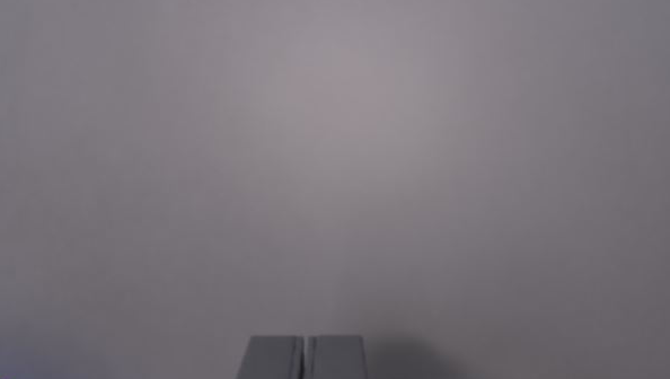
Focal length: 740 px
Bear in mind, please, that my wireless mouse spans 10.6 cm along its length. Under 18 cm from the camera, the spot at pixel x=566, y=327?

Yes

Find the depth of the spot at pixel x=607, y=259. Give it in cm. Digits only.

12.4

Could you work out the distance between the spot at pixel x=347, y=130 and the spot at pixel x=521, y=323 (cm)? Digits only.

5.2

